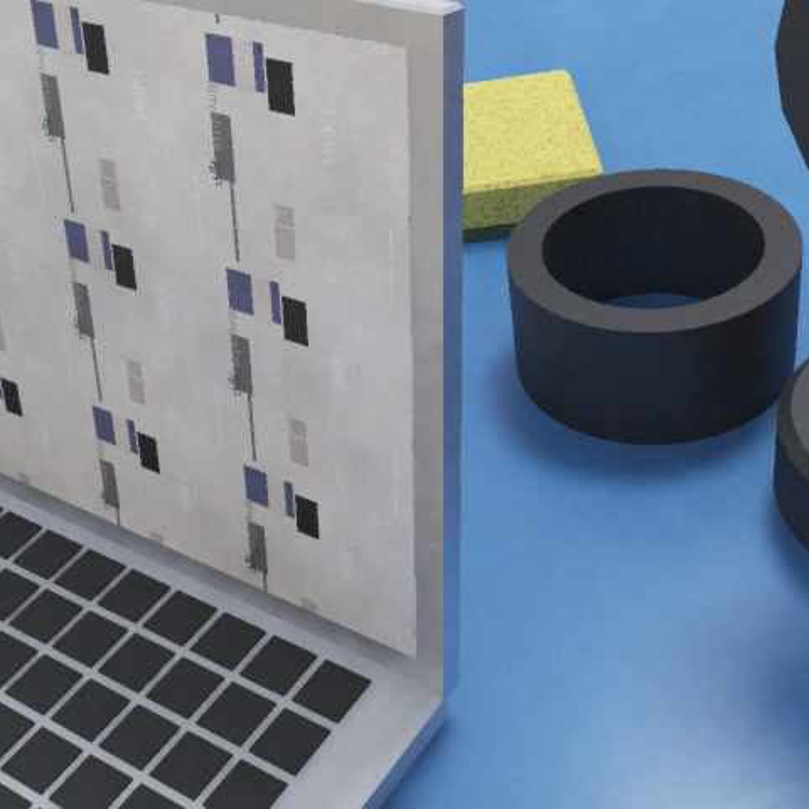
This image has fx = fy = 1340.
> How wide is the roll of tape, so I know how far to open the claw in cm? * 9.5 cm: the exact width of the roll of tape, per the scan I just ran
9.5 cm.
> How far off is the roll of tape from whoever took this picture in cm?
42.7 cm.
